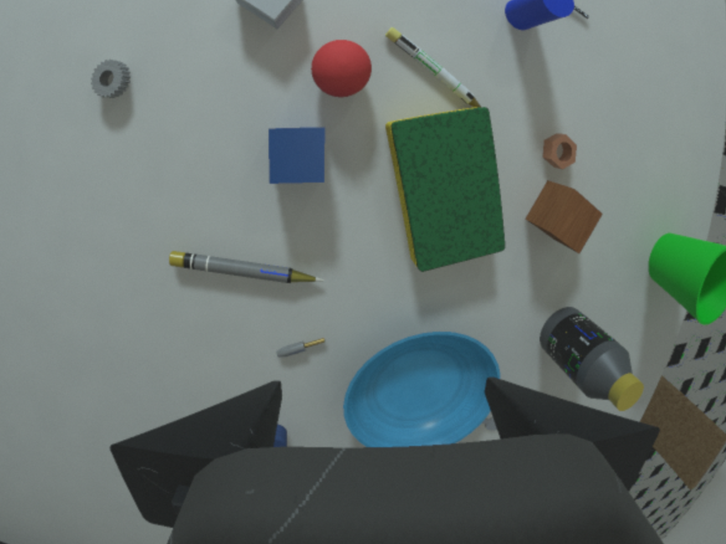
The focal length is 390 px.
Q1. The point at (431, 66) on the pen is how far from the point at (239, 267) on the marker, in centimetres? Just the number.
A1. 20.4

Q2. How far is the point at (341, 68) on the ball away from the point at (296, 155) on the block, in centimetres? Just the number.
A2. 6.2

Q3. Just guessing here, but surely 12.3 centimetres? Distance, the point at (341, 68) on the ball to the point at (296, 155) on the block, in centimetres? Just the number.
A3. 6.2

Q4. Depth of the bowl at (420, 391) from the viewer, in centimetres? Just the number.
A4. 35.8

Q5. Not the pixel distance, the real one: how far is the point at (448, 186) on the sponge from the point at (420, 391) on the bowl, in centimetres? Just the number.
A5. 19.7

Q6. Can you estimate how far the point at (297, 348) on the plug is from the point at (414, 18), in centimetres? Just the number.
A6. 27.5

